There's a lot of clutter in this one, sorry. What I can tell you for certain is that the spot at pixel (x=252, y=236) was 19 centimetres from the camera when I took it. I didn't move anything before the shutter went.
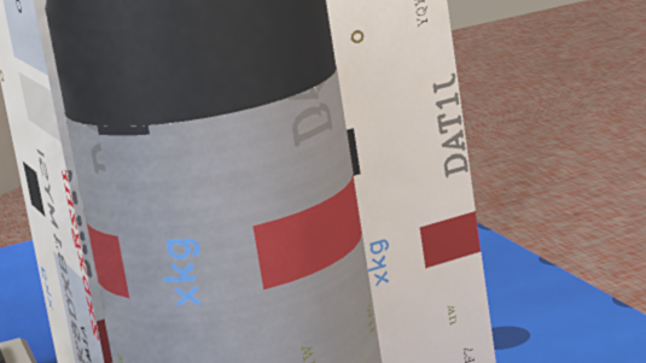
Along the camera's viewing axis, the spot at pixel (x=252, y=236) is 19 centimetres out.
